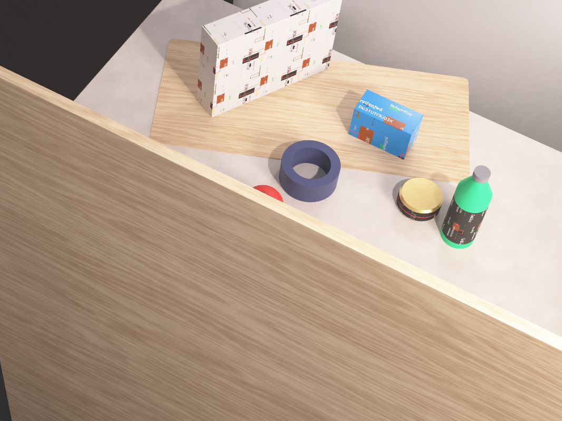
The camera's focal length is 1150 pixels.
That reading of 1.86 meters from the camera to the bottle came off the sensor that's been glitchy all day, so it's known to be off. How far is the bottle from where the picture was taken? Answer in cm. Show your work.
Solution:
Actual size ≈ 6.4 cm
Endpoints: (451, 200), (485, 213)
Size in the image = √((485 - 451)² + (213 - 200)²) = 36 px
Depth = focal length · actual size / size in the image = 1150 · 6.4 / 36 = 204.4 cm
